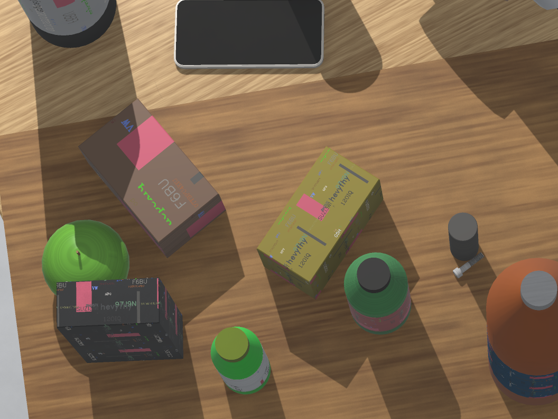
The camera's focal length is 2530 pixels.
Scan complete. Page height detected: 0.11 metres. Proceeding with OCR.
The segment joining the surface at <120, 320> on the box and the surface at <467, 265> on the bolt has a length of 0.36 metres.
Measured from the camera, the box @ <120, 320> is 2.25 metres away.
